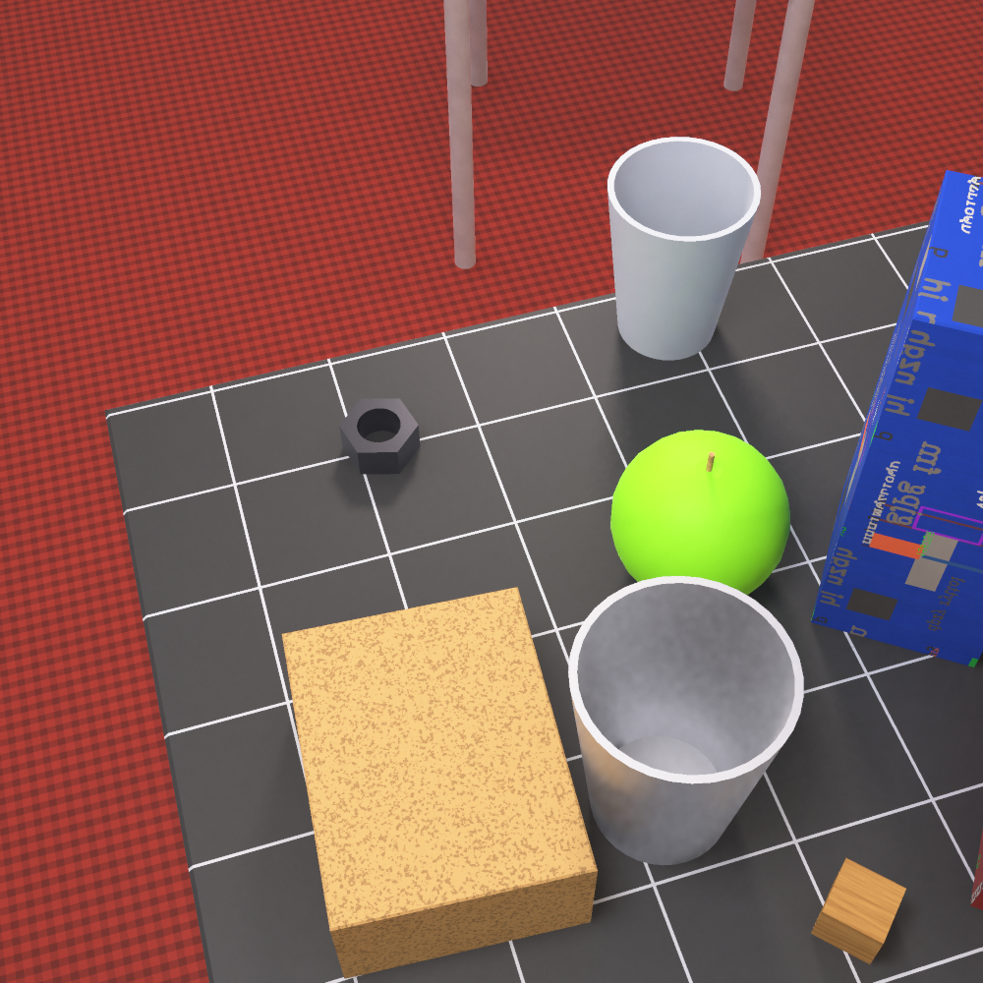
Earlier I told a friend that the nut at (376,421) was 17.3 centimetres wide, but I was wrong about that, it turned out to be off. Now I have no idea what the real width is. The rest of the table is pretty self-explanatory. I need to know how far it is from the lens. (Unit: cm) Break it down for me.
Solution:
Real size: about 3.6 cm
Endpoints: (341, 437), (419, 435)
Apparent size = sqrt((419 - 341)^2 + (437 - 435)^2) = 78 px
Focal length: about 1420 px
Distance = focal length * real size / apparent size = 1420 * 3.6 / 78 = 65.5 cm
